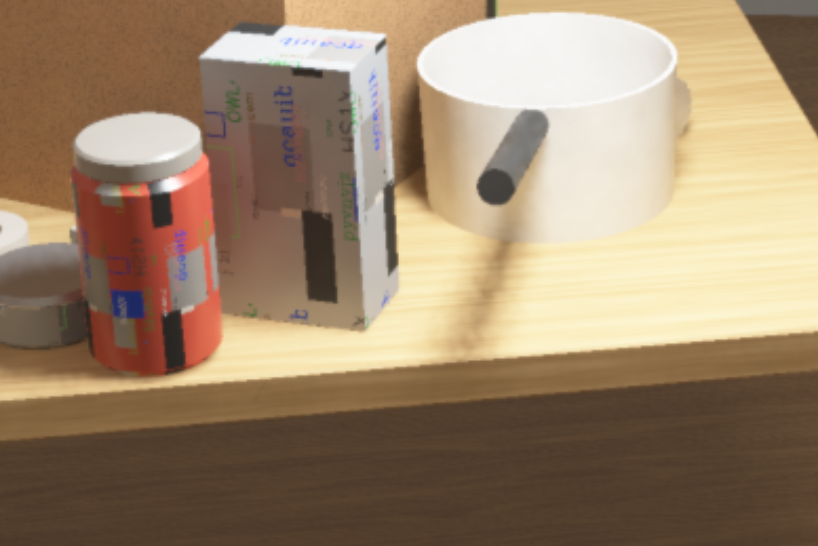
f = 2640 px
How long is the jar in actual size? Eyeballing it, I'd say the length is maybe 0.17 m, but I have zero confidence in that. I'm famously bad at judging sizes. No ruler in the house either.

0.15 m.

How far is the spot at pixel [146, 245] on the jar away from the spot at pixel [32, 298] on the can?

0.1 m.

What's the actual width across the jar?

0.08 m.

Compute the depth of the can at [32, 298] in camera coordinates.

1.57 m.

